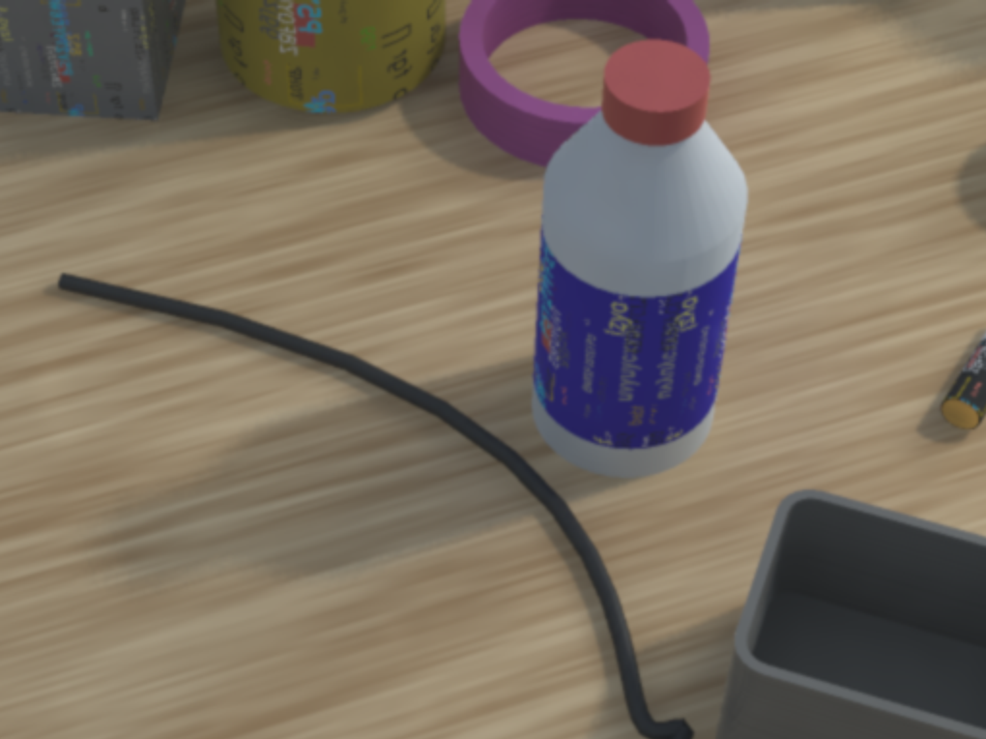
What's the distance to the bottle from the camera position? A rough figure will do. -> Its depth is about 64 centimetres.
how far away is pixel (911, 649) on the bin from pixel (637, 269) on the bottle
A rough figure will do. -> About 15 centimetres.
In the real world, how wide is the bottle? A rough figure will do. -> Maybe 6 centimetres.
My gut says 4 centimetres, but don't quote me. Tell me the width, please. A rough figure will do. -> 6 centimetres, roughly.
